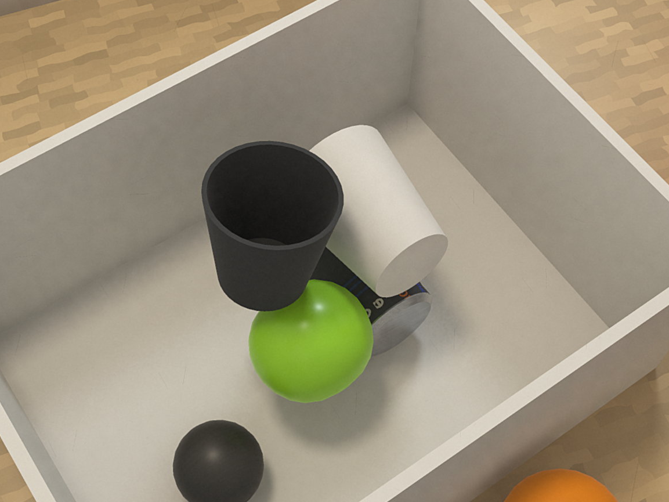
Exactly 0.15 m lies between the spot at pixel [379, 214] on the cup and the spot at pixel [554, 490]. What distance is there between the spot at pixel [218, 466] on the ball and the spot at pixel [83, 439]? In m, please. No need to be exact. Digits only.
0.09
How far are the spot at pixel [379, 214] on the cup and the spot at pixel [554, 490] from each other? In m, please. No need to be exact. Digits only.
0.15
